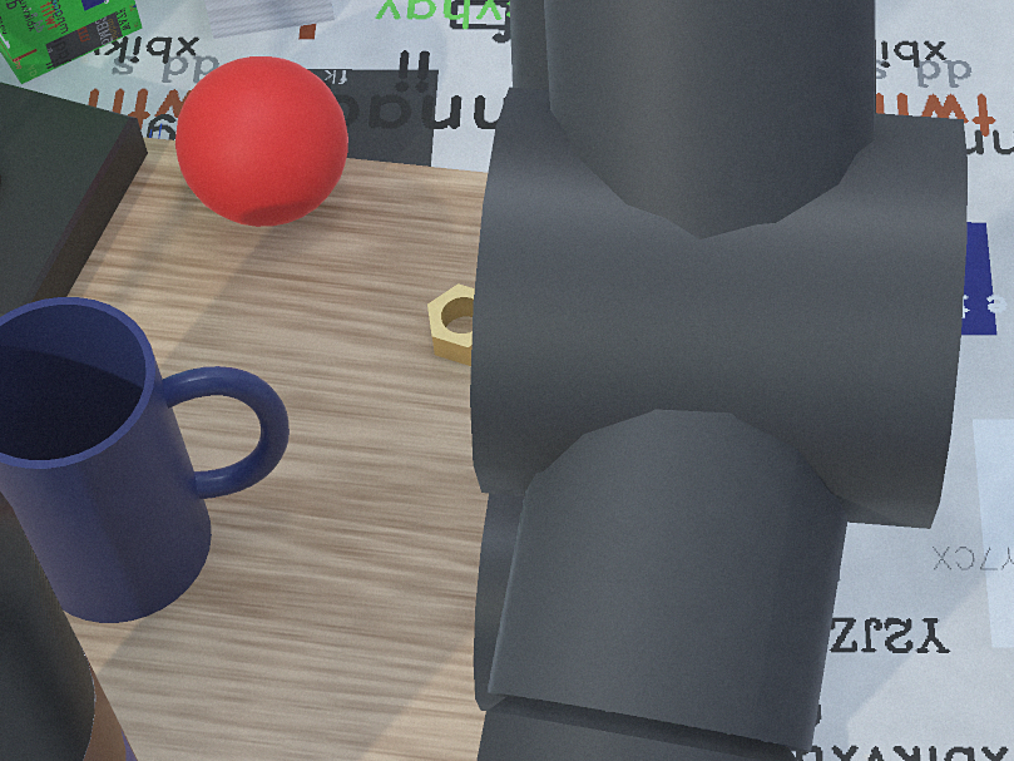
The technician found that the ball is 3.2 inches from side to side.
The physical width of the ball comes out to 3.2 inches.
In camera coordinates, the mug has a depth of 35.5 inches.
